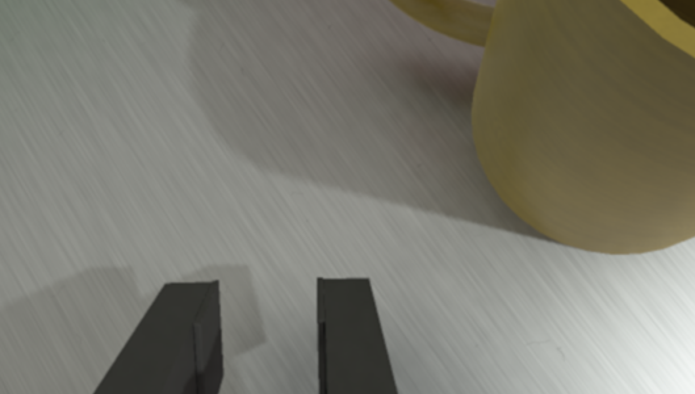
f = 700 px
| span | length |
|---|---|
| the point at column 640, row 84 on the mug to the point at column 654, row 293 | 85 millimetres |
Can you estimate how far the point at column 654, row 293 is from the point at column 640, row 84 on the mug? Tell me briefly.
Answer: Using the given value, 85 millimetres.
